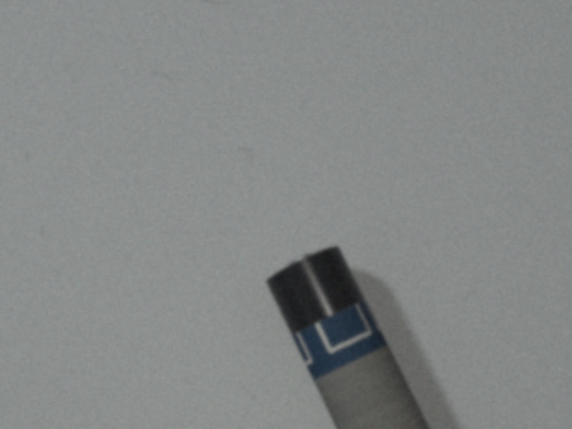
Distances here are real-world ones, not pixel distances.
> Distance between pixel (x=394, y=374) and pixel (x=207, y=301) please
4.7 centimeters.
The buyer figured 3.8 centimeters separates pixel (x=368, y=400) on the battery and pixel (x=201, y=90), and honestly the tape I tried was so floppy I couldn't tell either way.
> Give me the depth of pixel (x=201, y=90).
23.1 centimeters.
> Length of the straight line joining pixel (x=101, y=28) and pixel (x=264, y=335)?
8.5 centimeters.
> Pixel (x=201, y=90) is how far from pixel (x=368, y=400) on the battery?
8.5 centimeters.
